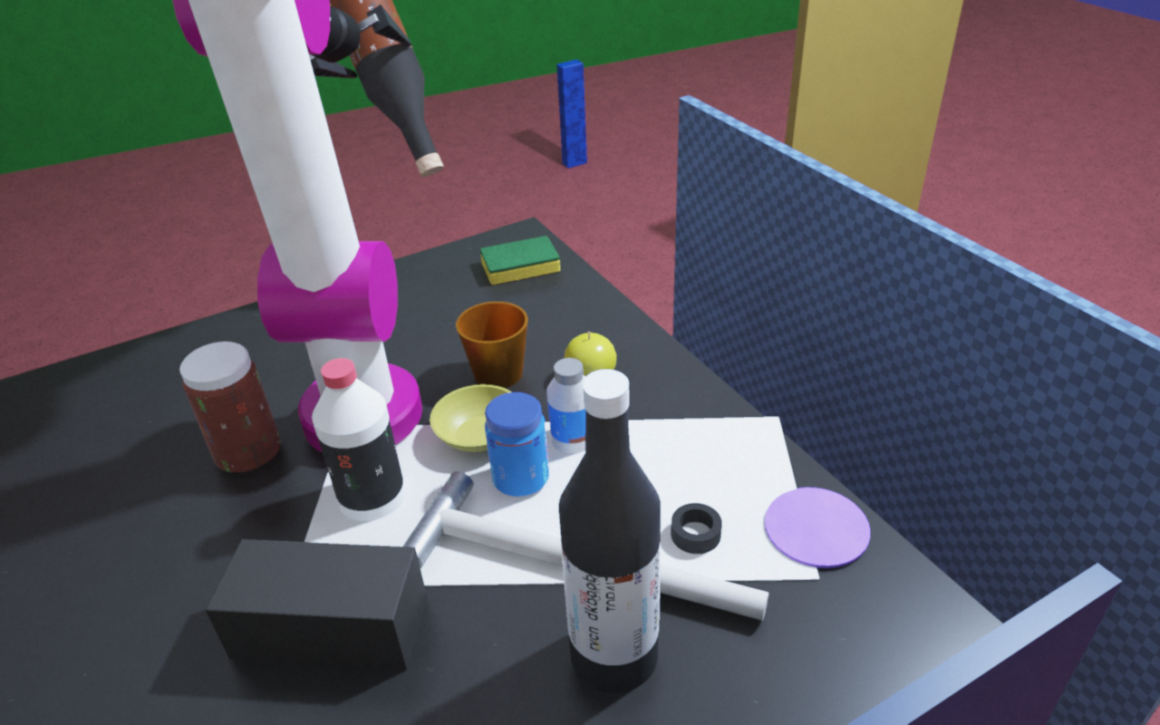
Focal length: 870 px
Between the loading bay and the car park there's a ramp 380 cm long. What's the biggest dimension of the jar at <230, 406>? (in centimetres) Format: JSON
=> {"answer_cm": 14.2}
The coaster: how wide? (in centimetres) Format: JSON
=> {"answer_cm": 9.8}
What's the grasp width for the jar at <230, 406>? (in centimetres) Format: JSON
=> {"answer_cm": 7}
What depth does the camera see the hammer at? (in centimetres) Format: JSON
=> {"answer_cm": 81.6}
